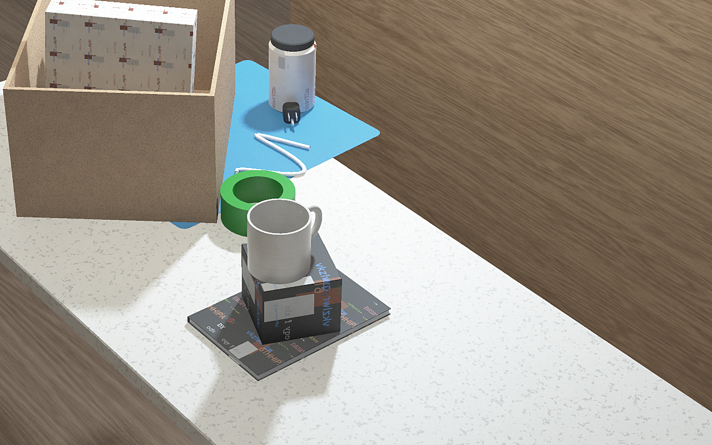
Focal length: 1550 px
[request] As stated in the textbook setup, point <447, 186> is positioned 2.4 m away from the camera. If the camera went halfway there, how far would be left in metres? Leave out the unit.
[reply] 1.2
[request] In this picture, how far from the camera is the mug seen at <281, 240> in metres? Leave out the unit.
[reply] 1.69
